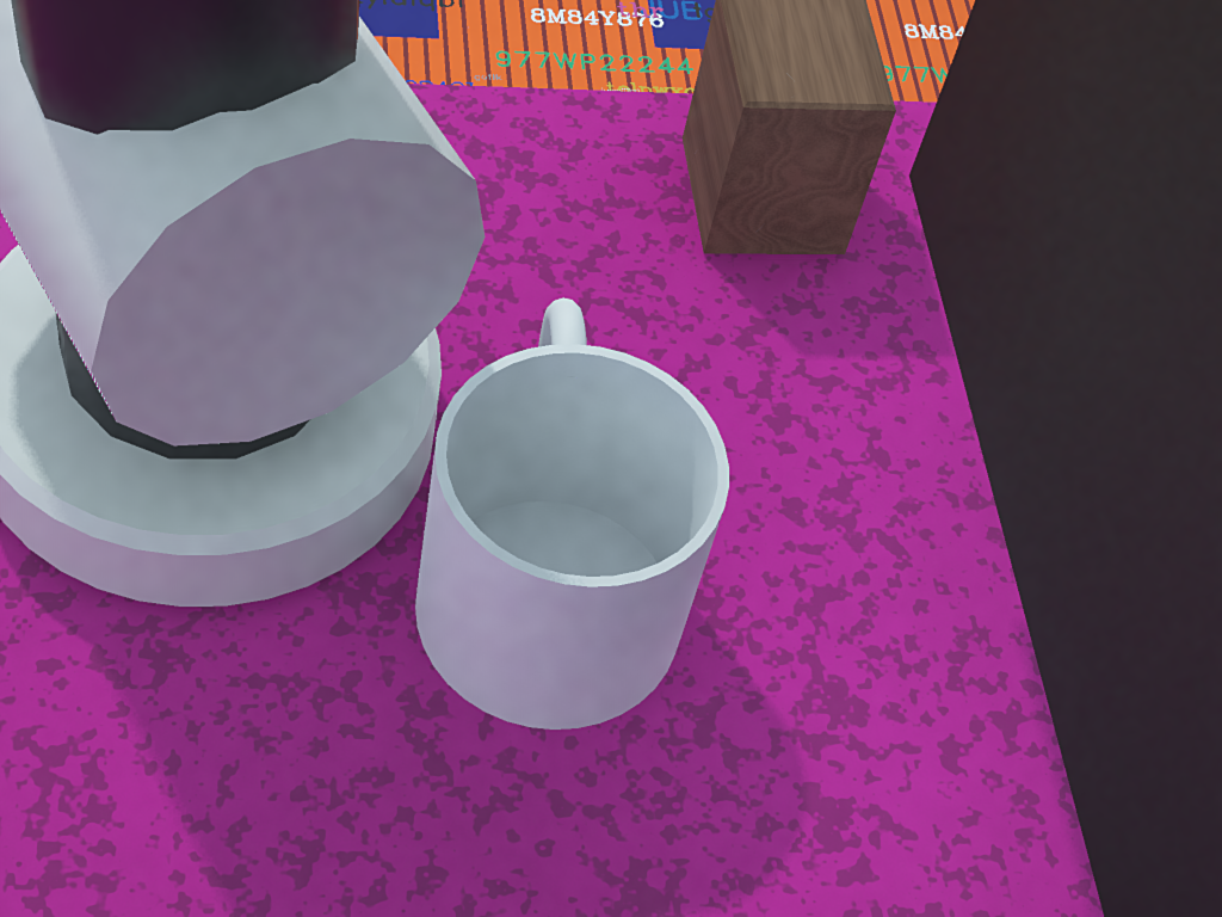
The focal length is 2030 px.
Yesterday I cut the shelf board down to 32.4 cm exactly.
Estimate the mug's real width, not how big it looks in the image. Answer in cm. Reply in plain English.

7.6 centimeters or so.

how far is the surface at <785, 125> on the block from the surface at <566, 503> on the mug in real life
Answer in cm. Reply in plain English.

Approximately 14 centimeters.

